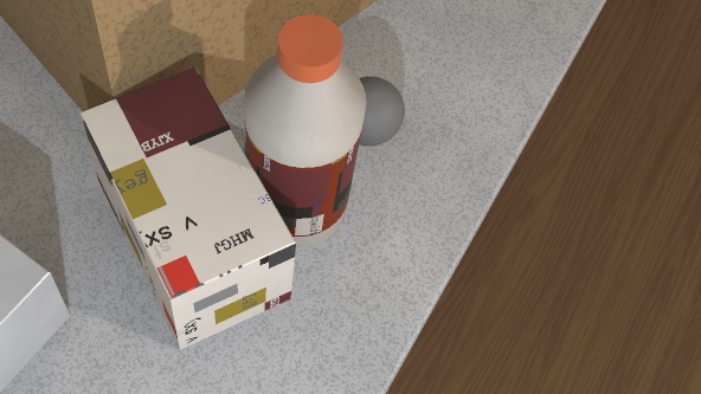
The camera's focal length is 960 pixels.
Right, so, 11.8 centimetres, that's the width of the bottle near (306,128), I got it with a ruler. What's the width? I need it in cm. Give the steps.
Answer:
Actual size: about 11.8 cm, as given
So the width is 11.8 cm.
